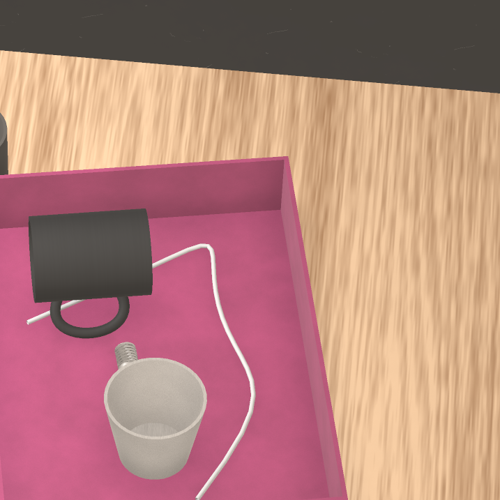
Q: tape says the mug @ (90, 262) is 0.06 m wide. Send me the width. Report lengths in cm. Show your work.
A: Physical size ~ 6.0 cm (as stated)
So the width is 6.0 cm.
